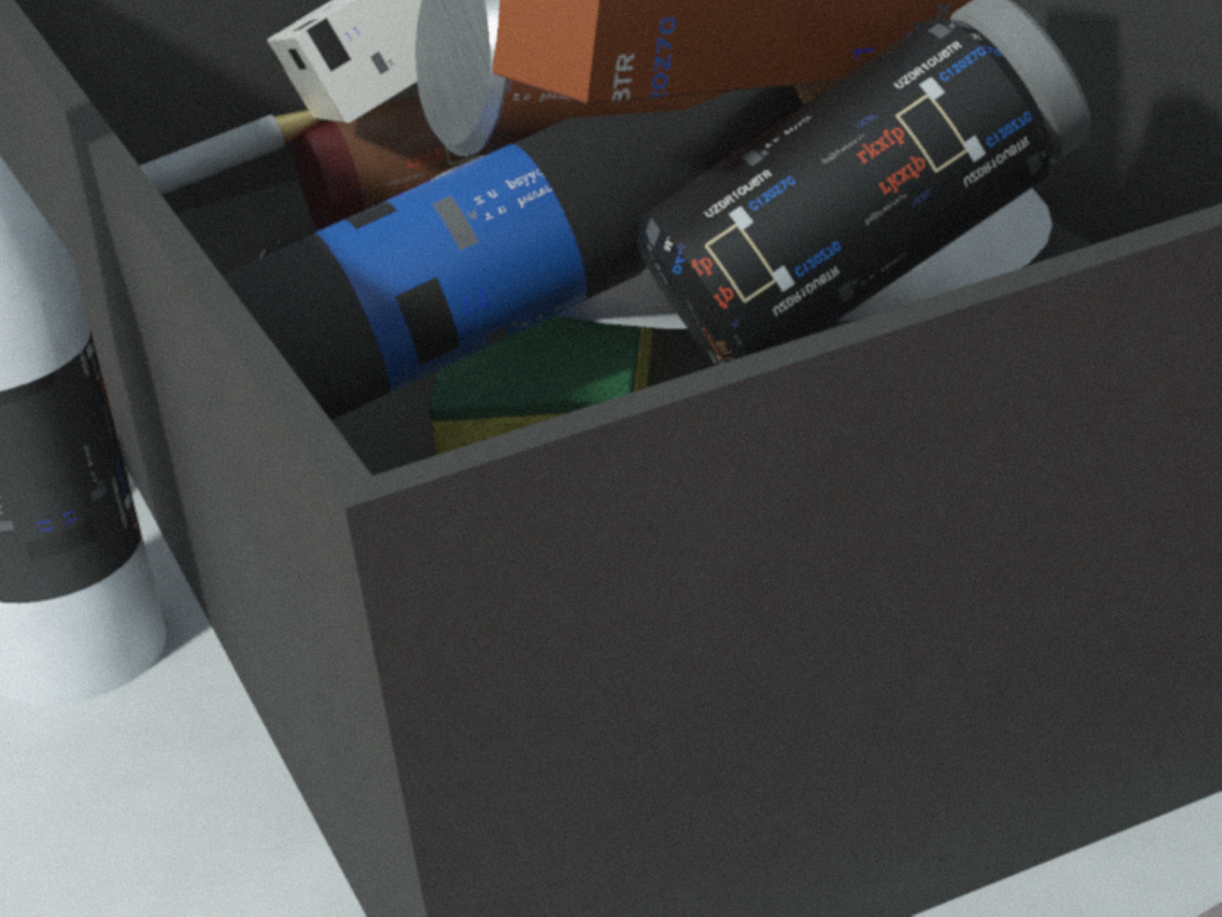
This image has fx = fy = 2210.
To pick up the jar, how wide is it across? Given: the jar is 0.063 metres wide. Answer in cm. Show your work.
Real size ≈ 6.3 cm (as stated)
So the width is 6.3 cm.
